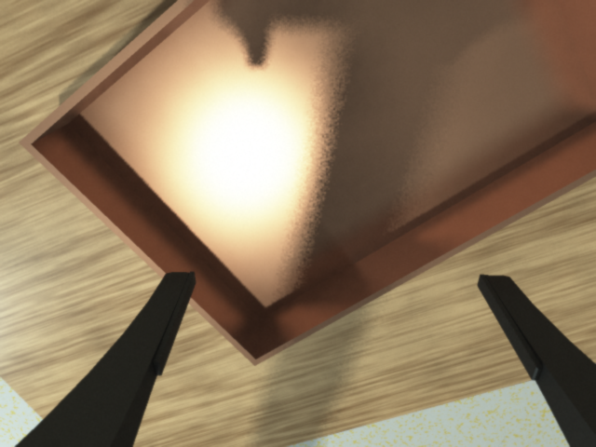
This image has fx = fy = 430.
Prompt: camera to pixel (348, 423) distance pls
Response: 36.1 centimetres.

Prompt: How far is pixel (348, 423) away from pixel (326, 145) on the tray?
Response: 24.4 centimetres.

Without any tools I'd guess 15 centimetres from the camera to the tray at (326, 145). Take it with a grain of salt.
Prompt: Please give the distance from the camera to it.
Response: 24.6 centimetres.

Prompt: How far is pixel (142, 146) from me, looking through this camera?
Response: 24.5 centimetres.

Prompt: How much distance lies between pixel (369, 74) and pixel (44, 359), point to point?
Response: 30.9 centimetres.

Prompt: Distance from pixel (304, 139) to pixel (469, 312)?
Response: 17.6 centimetres.

